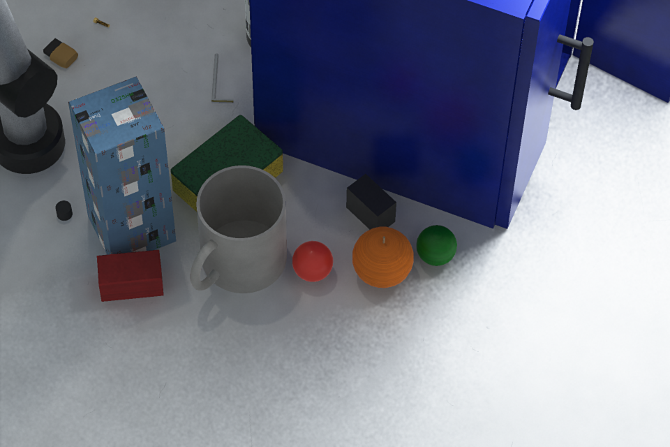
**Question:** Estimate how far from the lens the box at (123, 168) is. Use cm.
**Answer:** 199

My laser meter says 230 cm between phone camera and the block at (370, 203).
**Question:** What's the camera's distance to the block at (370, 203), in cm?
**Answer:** 230

